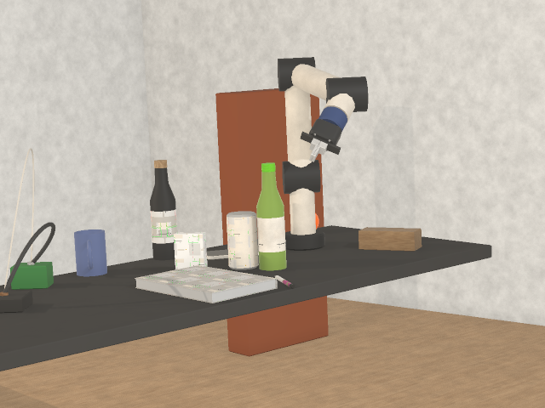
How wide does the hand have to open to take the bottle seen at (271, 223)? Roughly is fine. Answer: The bottle seen at (271, 223): about 6 cm.
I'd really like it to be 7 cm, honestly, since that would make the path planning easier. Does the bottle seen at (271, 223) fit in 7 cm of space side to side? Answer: yes
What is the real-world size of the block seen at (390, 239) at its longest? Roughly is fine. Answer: Roughly 14 cm.
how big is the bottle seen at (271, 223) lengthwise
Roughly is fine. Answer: Maybe 23 cm.
